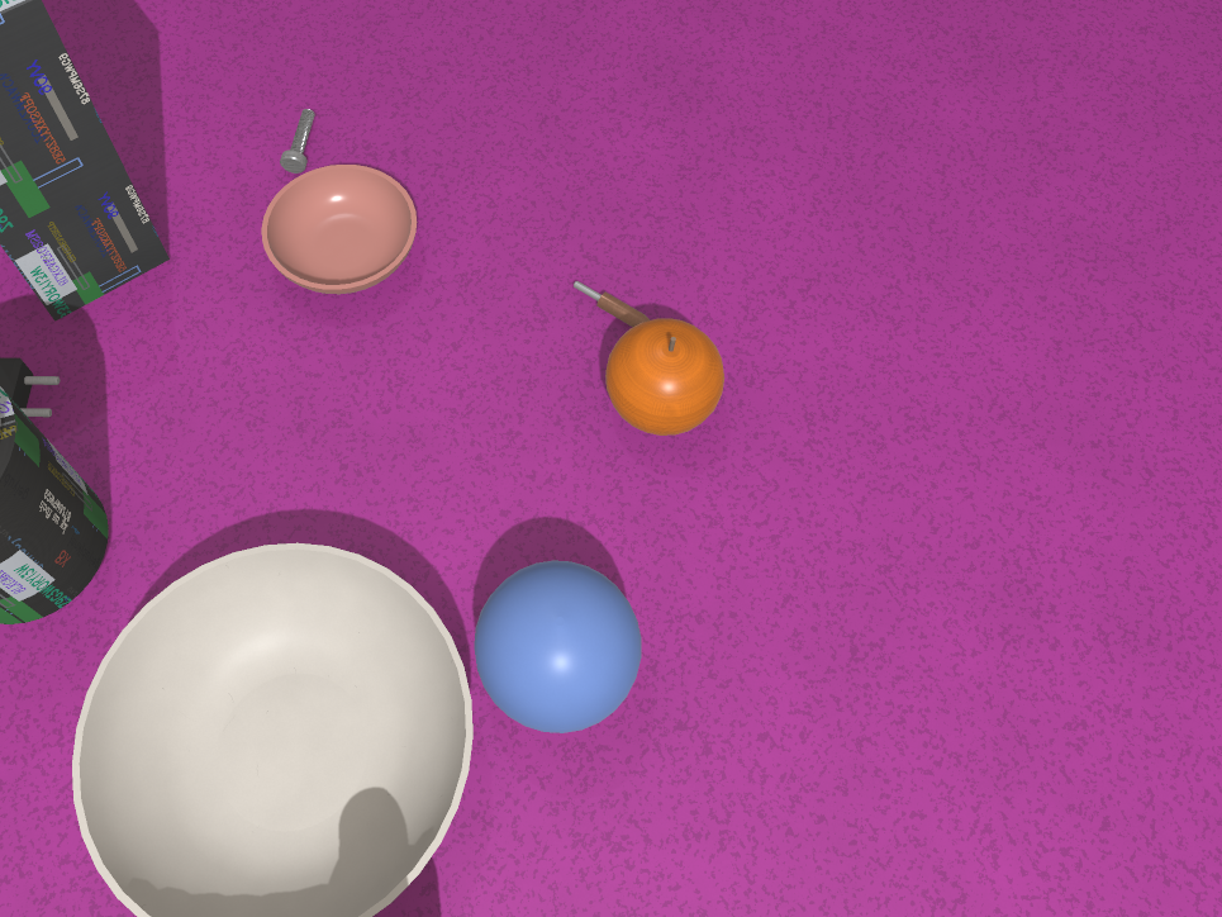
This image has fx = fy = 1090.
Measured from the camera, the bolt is 651 mm away.
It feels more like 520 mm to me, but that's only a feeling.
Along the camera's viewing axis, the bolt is 651 mm out.
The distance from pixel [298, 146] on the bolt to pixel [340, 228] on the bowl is 63 mm.
